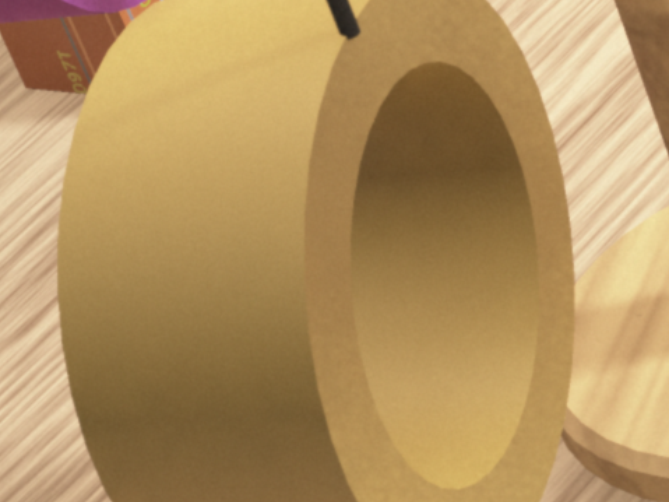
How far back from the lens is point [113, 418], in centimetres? 58 cm.
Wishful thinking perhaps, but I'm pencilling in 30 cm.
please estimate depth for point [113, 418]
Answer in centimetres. 58 cm.
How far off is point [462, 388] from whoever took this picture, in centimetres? 64 cm.
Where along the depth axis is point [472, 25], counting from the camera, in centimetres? 62 cm.
